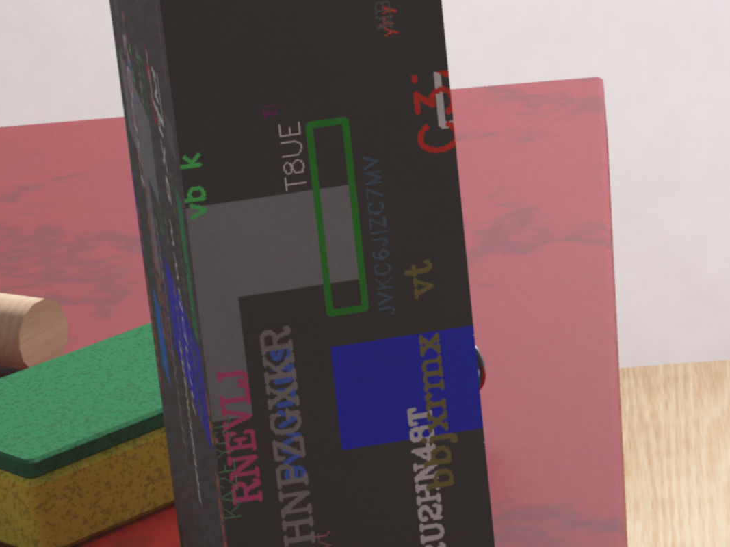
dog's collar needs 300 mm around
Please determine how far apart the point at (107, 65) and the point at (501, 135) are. 2011 mm.
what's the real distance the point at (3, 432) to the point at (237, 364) 250 mm.
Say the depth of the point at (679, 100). 3242 mm.
